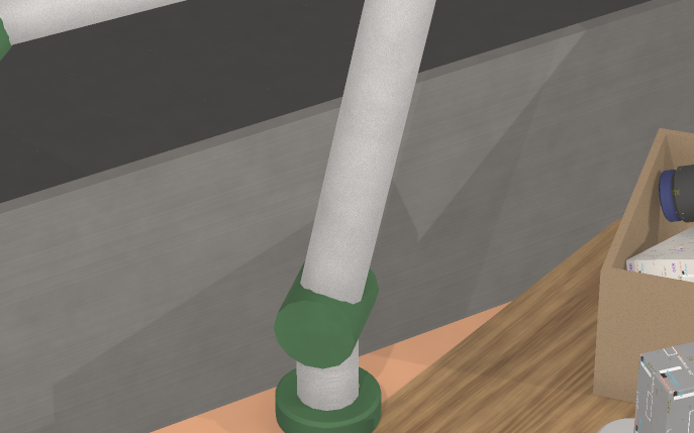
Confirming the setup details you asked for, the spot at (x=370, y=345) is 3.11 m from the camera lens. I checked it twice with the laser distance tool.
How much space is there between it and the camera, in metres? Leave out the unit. 3.11
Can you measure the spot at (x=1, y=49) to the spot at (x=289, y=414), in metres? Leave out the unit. 0.52
